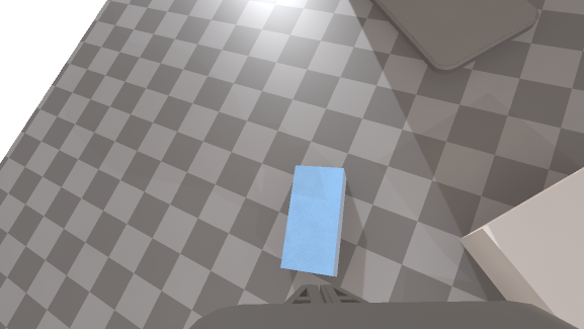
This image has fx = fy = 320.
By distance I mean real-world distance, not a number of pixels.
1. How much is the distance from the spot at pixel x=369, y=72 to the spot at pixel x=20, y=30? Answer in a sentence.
It's about 260.9 centimetres.
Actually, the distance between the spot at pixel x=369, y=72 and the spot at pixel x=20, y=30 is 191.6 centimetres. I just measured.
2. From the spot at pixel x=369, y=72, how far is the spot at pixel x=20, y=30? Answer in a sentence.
The answer is 191.6 centimetres.
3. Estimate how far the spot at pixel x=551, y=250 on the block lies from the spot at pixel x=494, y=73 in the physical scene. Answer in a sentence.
It comes to 8.7 centimetres.
